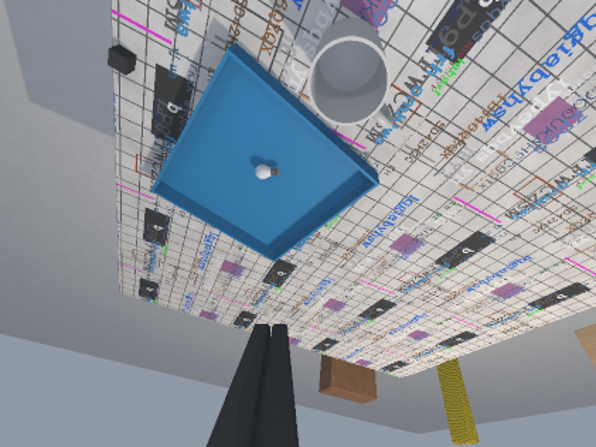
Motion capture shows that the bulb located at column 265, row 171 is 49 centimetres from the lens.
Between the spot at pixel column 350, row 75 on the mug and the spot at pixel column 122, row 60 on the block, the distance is 31.3 centimetres.
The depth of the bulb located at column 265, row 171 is 49 centimetres.
